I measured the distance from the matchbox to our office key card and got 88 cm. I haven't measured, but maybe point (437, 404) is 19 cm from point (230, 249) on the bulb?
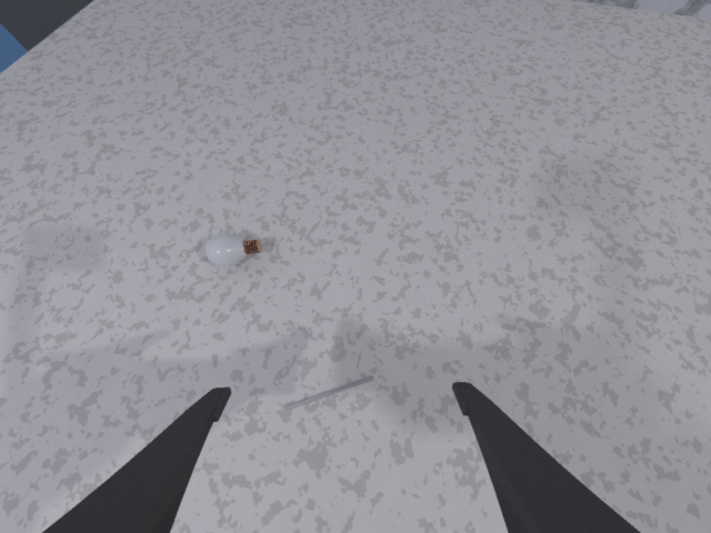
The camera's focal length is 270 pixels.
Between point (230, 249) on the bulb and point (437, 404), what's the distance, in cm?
22 cm
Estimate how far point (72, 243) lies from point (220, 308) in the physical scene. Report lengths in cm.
18 cm
